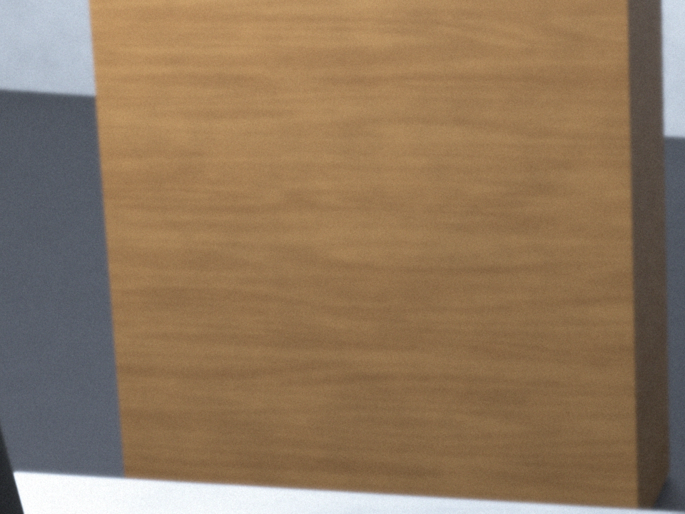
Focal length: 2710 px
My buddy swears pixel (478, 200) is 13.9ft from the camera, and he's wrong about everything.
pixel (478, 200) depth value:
8.3ft.
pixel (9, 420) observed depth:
9.9ft.
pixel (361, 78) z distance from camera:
8.3ft.
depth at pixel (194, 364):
8.7ft.
